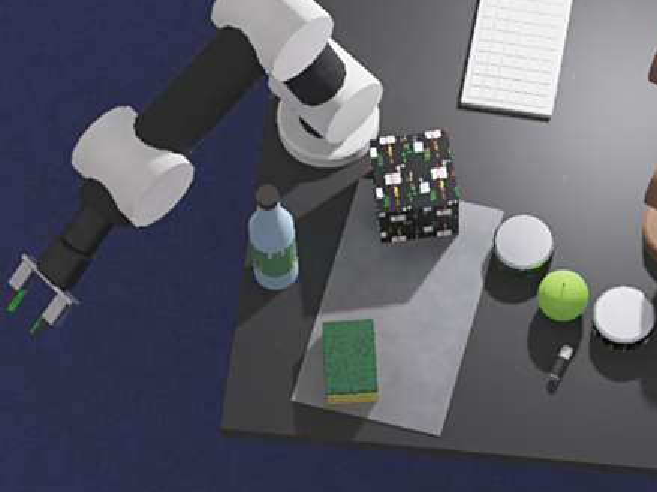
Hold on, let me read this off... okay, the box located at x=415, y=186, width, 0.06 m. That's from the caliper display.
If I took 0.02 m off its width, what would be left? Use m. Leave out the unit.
0.04
